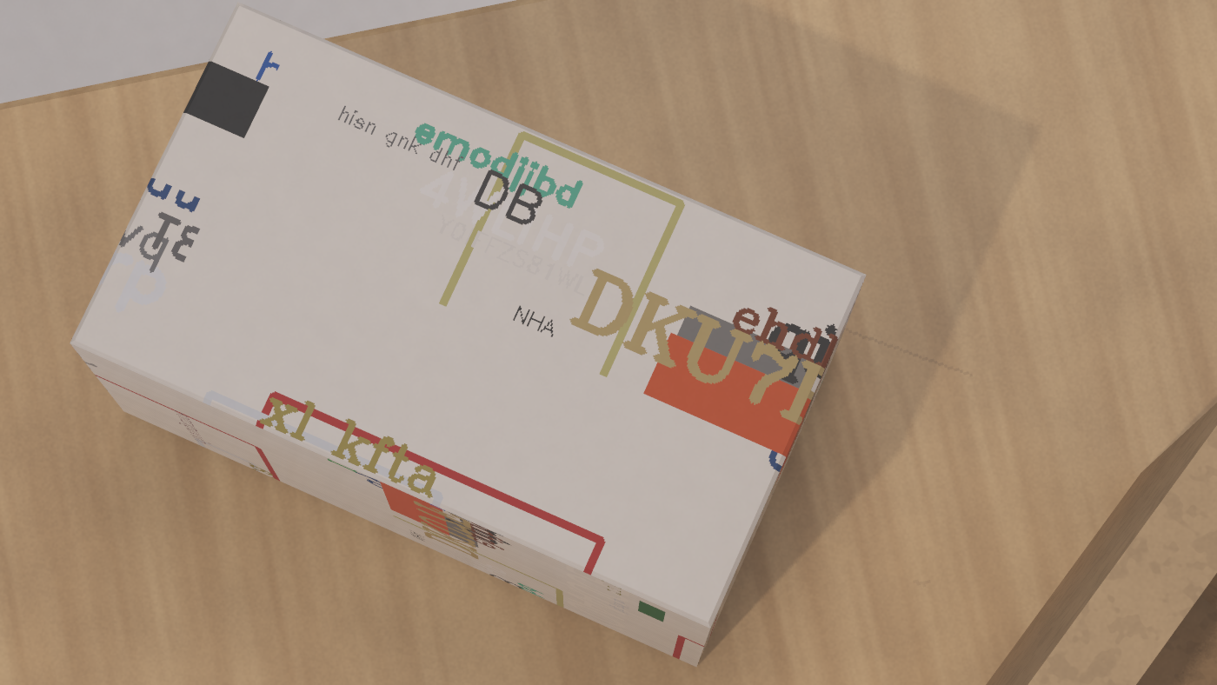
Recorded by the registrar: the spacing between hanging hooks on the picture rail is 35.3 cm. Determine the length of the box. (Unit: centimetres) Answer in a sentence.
It comes to about 12.7 cm.
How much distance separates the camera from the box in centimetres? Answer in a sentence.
I'd say 57 cm.
